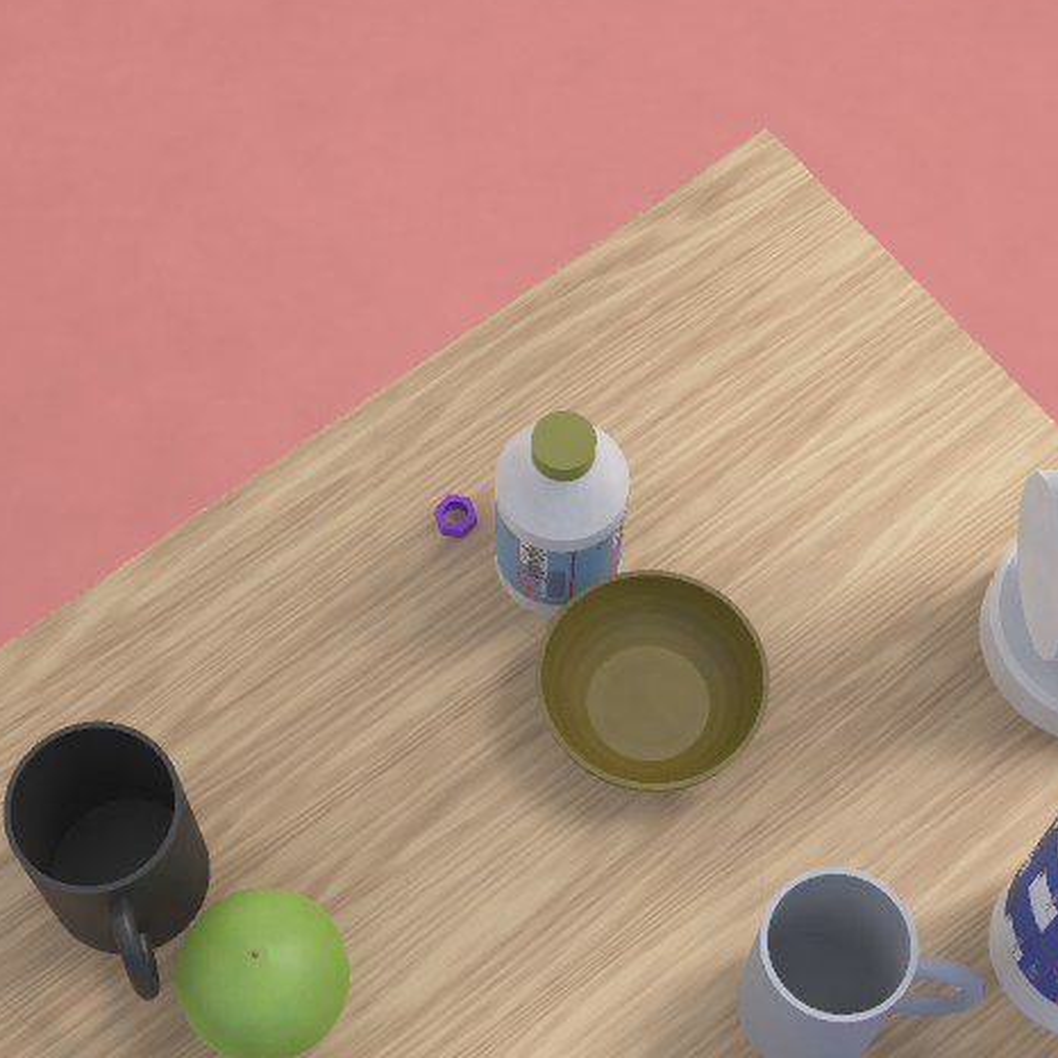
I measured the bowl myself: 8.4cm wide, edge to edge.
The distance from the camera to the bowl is 89.3cm.
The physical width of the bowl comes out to 8.4cm.
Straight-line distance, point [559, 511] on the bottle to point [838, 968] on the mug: 19.3cm.
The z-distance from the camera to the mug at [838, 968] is 84.6cm.
